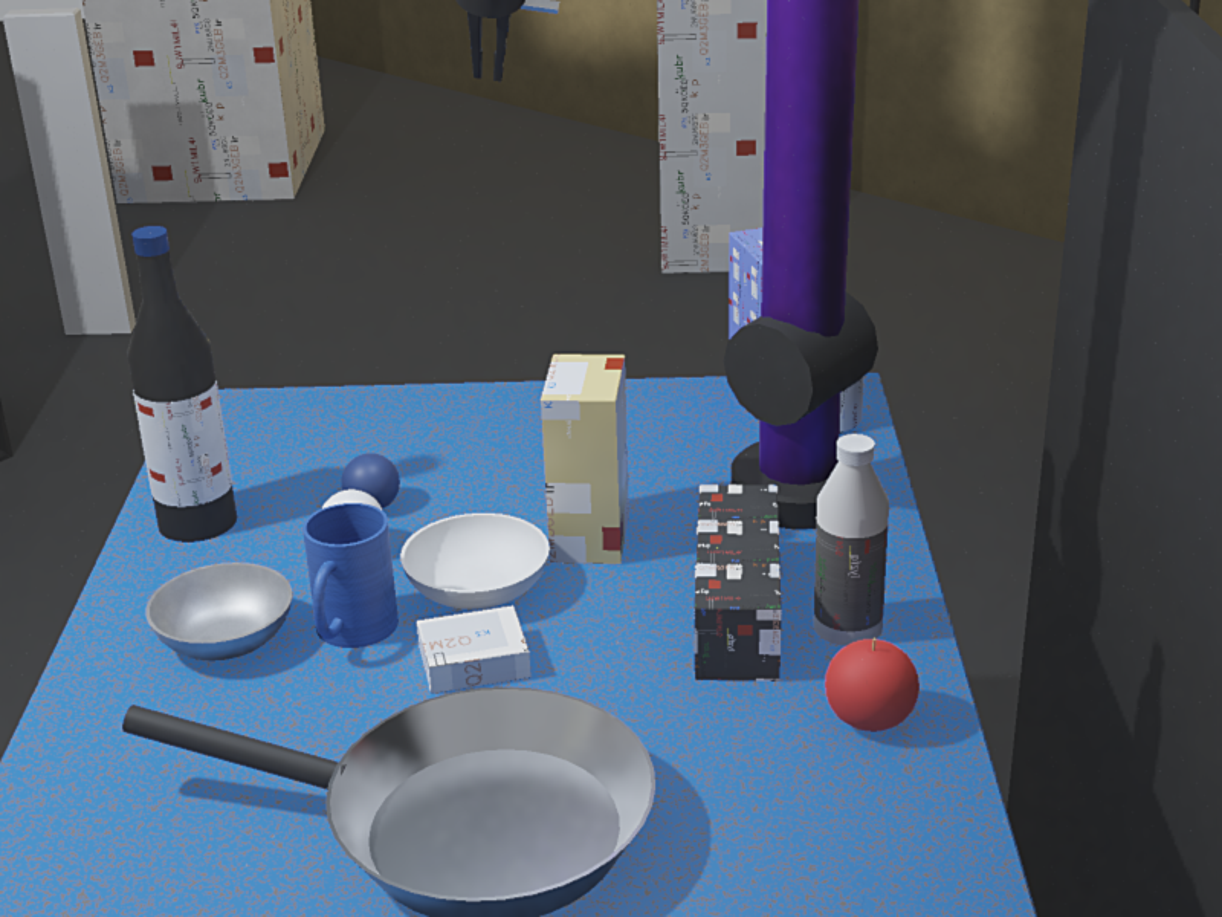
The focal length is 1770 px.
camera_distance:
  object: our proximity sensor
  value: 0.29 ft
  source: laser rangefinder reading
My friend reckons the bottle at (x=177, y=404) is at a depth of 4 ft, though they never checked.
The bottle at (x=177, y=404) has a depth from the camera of 5 ft.
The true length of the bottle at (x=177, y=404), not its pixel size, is 1 ft.
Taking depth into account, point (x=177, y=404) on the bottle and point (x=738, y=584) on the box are 2 ft apart.
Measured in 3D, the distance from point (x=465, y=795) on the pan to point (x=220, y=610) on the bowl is 1 ft.
